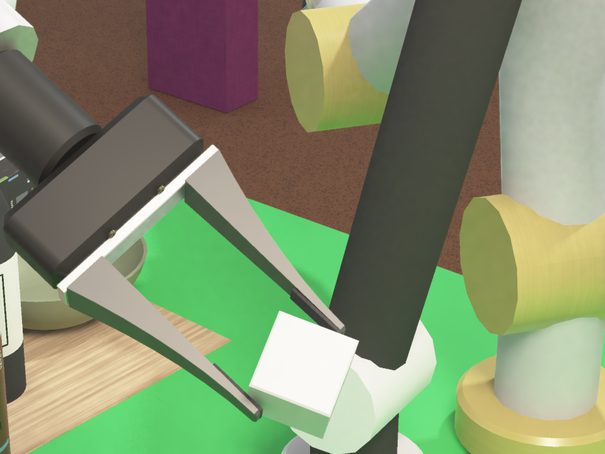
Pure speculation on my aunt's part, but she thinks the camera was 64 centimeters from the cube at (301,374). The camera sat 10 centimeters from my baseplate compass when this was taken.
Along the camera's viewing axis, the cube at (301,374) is 81 centimeters out.
